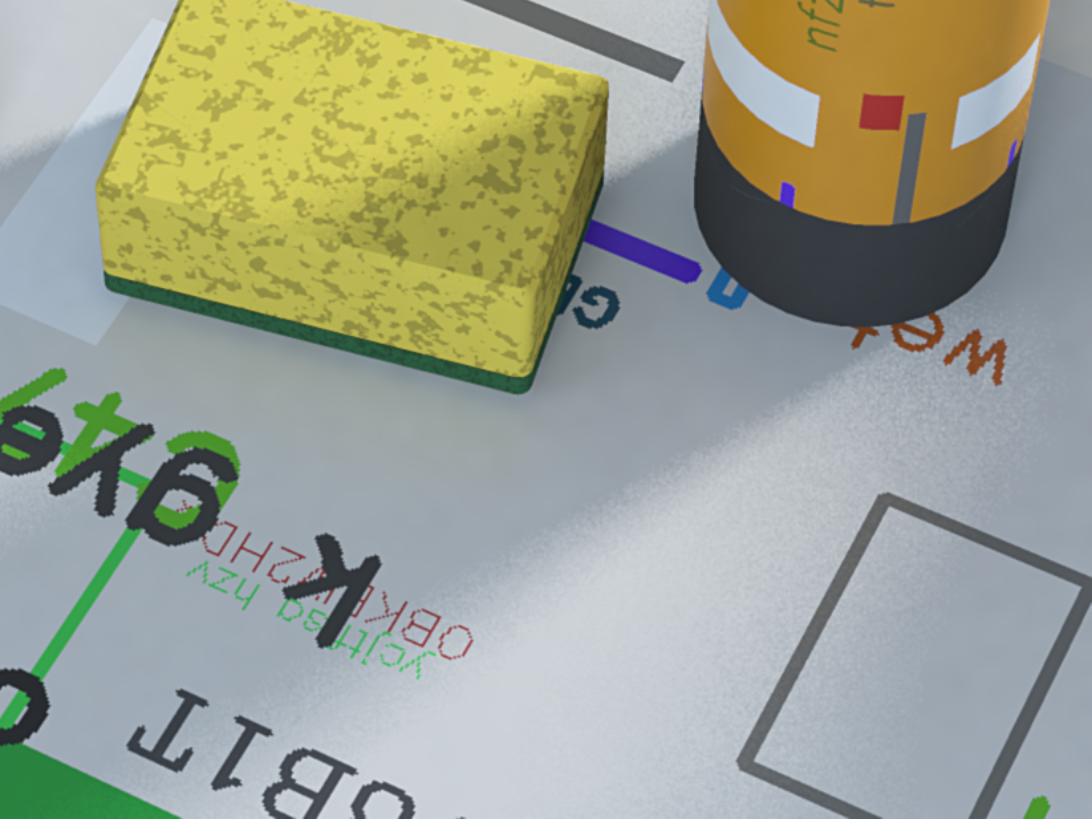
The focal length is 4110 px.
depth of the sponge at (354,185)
It's about 94.3 centimetres away.

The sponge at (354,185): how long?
11.2 centimetres, roughly.

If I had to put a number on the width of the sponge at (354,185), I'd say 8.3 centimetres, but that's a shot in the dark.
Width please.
It measures about 7.7 centimetres.

